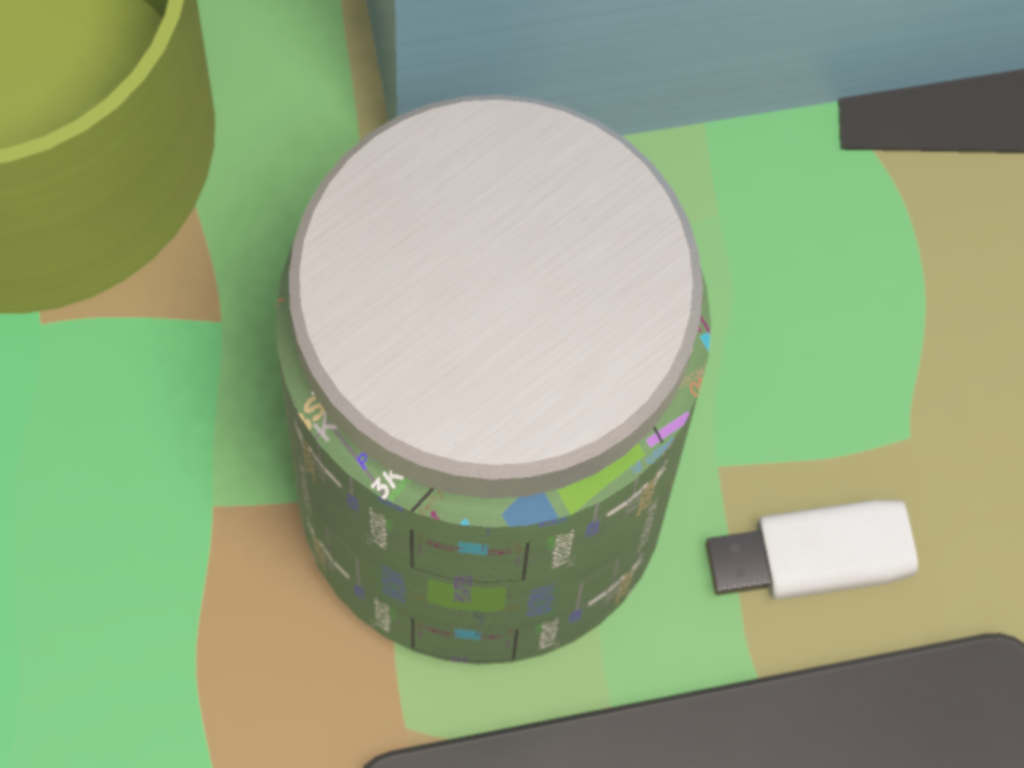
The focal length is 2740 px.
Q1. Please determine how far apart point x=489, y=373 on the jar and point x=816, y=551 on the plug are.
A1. About 13.7 centimeters

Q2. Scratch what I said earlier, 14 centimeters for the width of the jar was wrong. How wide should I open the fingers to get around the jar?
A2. About 7.8 centimeters

